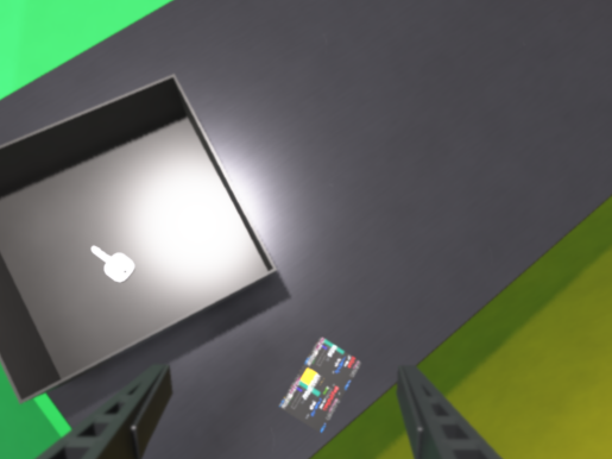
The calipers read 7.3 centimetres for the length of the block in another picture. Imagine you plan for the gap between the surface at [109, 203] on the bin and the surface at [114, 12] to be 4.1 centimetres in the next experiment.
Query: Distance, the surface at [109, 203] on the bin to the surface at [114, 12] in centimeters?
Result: about 109.6 centimetres
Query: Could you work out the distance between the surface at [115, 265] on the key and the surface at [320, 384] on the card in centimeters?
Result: about 25.1 centimetres
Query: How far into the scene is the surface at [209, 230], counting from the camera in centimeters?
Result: about 49.1 centimetres
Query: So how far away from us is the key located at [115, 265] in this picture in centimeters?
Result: about 47 centimetres
